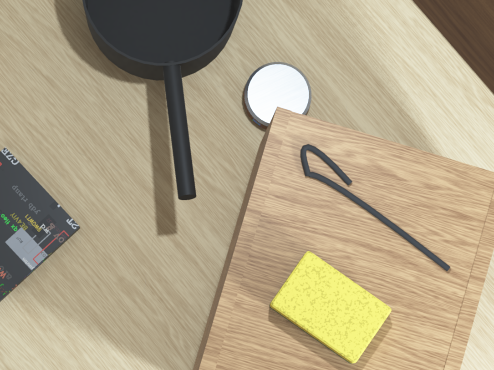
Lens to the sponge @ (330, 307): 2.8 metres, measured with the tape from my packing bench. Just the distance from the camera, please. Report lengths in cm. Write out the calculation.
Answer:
Depth ≈ 280.0 cm (as stated)
So the depth is 280.0 cm.
